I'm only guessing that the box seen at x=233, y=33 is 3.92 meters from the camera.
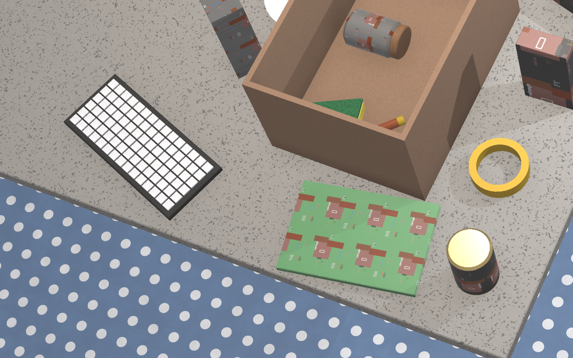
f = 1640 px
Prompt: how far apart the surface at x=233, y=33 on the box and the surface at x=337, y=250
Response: I get 0.42 meters.

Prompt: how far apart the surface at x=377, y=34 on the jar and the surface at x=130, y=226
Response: It's about 1.14 meters.

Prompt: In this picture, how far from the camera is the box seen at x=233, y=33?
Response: Roughly 2.86 meters from the viewpoint.

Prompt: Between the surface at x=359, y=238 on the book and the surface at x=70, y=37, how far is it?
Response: Approximately 0.73 meters.

